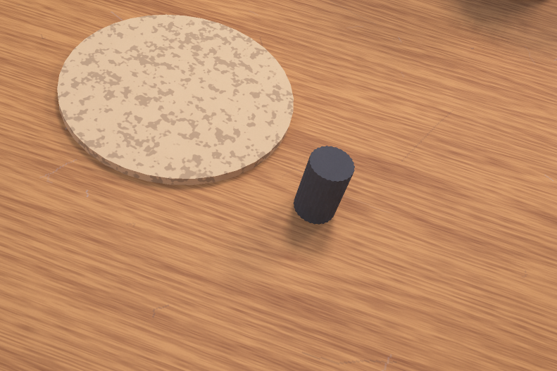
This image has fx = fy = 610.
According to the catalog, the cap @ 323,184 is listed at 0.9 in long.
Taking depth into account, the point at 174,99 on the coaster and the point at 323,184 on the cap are 2.4 in apart.
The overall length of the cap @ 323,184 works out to 0.9 in.
